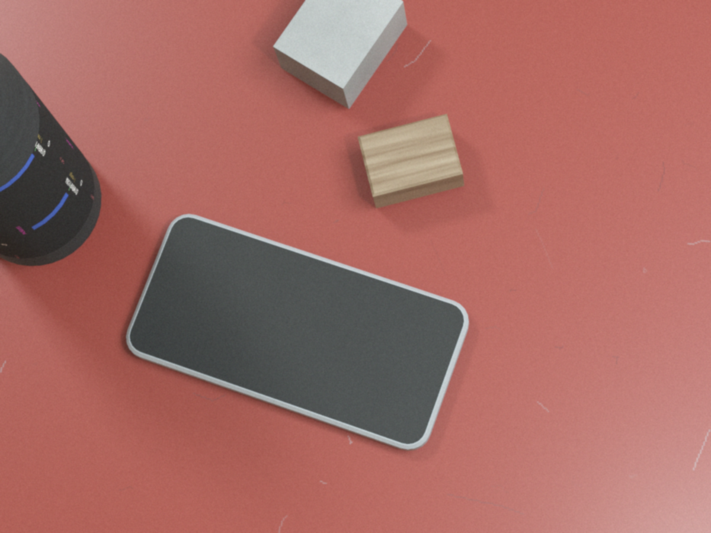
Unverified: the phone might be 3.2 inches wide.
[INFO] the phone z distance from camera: 32.7 inches
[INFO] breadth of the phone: 2.9 inches
